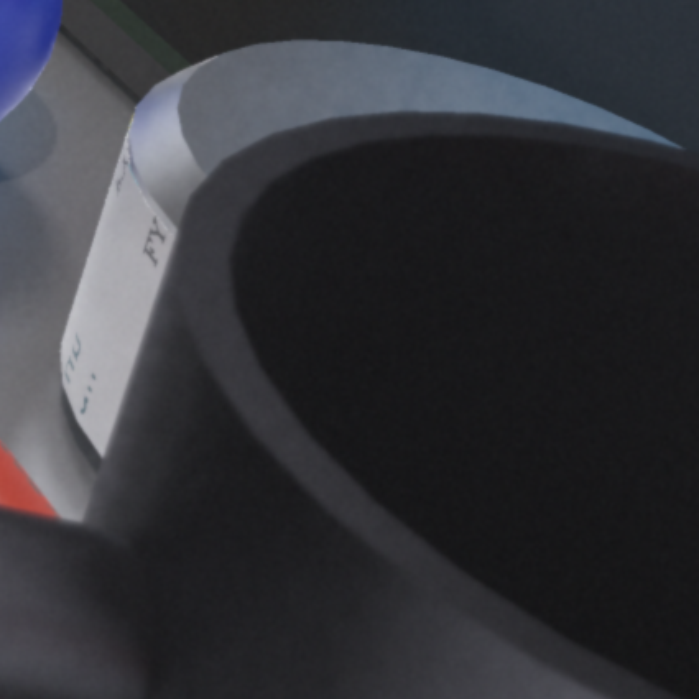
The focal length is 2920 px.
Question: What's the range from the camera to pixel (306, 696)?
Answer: 5.3 in

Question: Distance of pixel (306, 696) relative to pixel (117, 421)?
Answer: 1 in

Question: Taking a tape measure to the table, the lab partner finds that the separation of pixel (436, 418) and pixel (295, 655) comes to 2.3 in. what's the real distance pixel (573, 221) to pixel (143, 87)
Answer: 8.4 in

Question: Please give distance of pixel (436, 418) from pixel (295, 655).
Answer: 2.3 in

